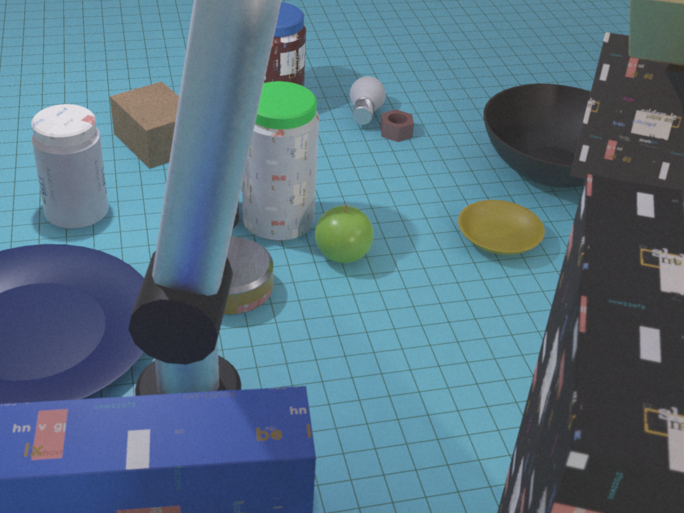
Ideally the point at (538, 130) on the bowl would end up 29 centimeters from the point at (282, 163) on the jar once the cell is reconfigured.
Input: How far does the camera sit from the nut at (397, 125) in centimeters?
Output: 115.1 centimeters
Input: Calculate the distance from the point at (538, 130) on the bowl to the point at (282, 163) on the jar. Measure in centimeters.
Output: 39.6 centimeters
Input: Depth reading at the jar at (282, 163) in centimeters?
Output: 92.8 centimeters
